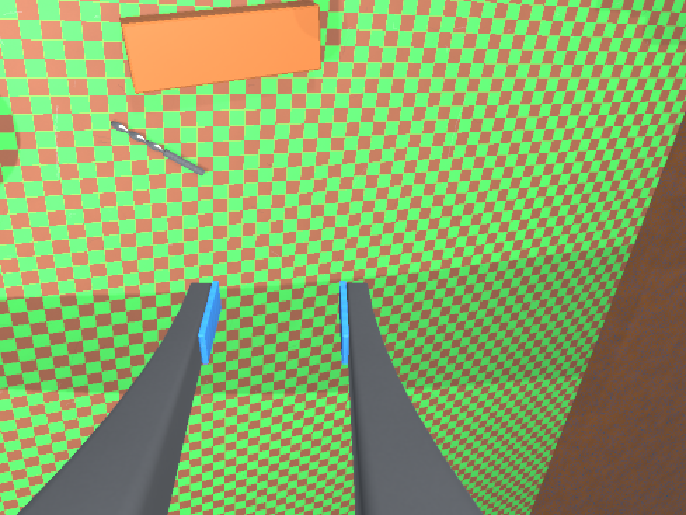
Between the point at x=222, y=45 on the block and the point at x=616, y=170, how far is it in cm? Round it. 44
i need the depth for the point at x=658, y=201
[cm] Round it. 170
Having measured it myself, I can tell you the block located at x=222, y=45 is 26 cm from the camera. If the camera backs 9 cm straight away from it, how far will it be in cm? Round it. 35
